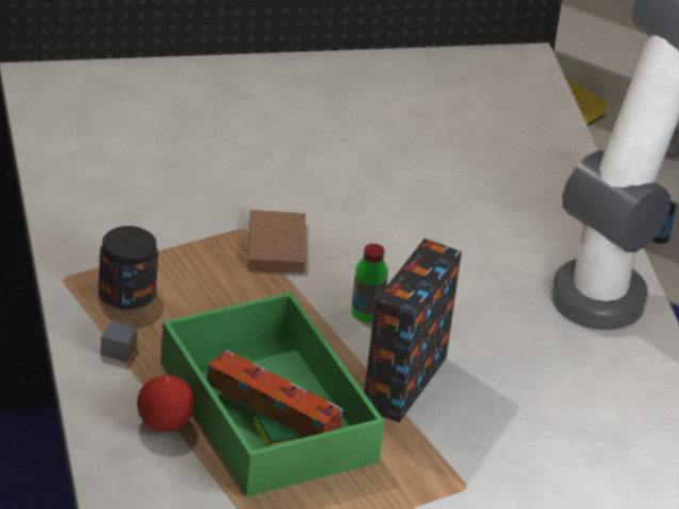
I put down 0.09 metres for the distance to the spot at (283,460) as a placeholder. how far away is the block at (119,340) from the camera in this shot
3.85 metres or so.
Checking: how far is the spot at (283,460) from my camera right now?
Approximately 3.65 metres.
